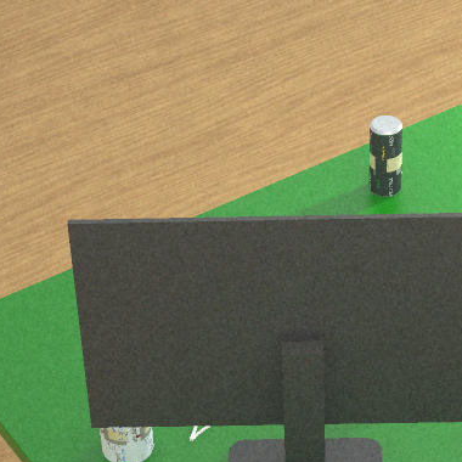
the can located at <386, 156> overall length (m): 0.14
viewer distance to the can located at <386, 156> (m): 3.32
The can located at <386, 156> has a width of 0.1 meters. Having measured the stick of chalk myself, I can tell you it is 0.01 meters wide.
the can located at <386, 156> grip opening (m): 0.1
